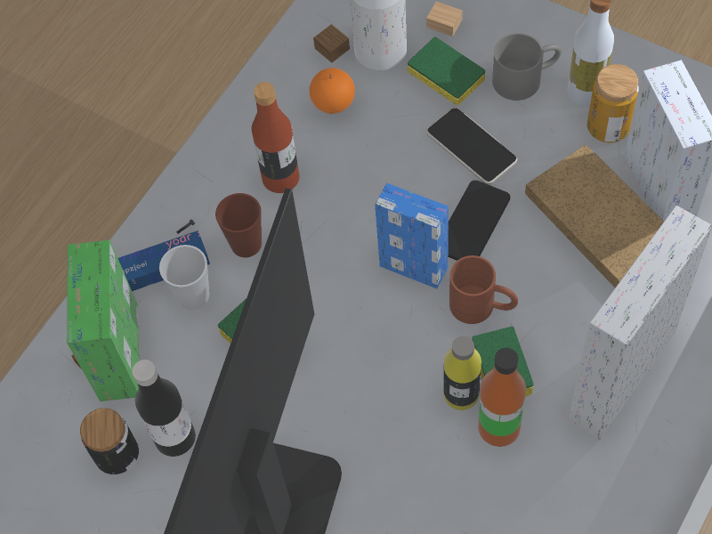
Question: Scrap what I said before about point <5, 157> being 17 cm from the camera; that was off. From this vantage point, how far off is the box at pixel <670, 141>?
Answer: 188 cm from the camera.

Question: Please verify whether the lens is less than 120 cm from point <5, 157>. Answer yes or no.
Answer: no

